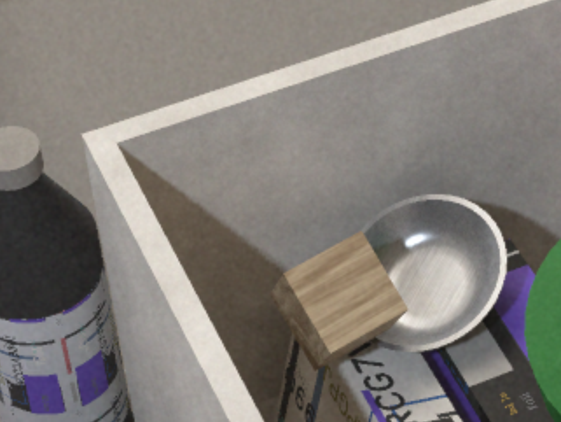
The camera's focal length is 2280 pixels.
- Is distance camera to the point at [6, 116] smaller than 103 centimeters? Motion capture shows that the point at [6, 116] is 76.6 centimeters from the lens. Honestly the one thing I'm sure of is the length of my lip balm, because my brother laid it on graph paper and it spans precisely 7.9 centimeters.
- yes
